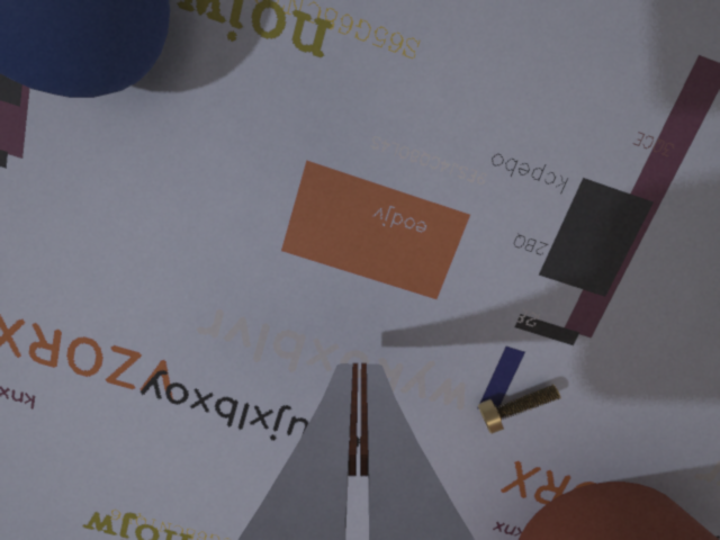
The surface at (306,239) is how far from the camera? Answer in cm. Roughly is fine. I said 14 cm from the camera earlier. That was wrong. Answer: About 12 cm
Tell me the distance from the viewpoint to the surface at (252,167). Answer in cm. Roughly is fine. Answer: About 12 cm
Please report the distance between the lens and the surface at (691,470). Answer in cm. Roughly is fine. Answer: About 14 cm
